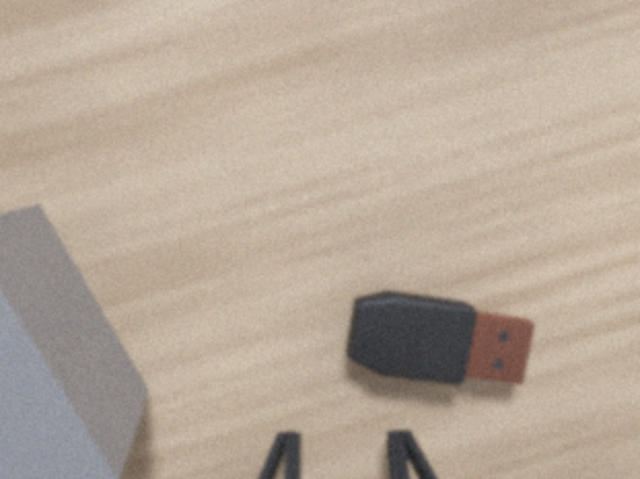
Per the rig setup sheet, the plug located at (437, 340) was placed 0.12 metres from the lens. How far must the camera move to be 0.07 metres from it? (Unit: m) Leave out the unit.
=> 0.05
